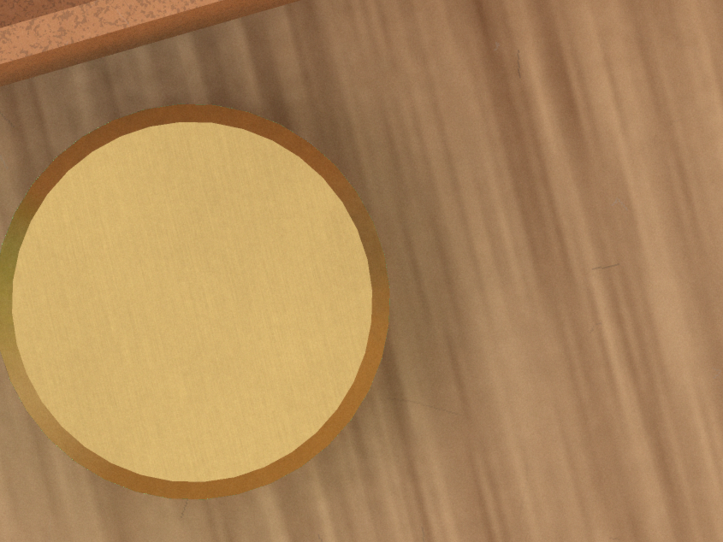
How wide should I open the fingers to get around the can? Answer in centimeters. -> Roughly 8.4 centimetres
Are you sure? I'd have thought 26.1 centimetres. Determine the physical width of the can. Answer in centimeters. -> Roughly 8.4 centimetres
